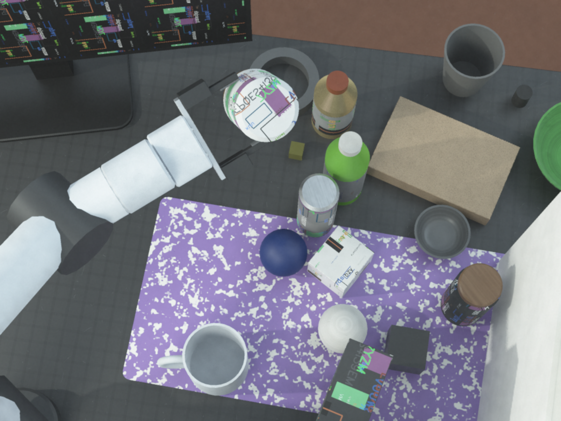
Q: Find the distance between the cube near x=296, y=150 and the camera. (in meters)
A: I'd estimate 1.43 metres.
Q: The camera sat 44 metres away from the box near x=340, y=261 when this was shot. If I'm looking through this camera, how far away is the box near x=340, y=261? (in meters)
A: That 44 metres doesn't fit this picture. I'd estimate 1.35 metres.
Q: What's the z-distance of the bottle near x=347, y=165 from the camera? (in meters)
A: Depth: 1.29 metres.
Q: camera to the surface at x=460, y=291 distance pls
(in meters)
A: Around 1.25 metres.
